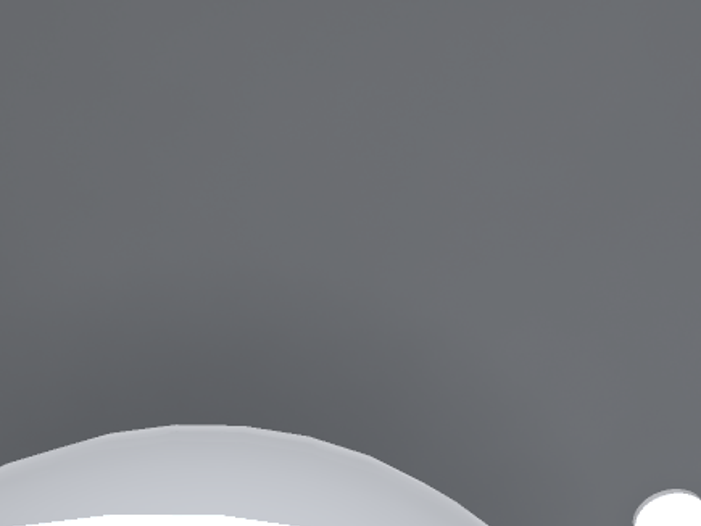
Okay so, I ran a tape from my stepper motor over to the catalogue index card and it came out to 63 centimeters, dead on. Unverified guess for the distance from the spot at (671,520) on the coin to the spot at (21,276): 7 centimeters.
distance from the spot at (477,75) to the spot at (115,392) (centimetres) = 12
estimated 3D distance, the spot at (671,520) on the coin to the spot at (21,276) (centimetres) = 18
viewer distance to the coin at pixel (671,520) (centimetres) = 22
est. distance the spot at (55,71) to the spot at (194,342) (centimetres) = 7
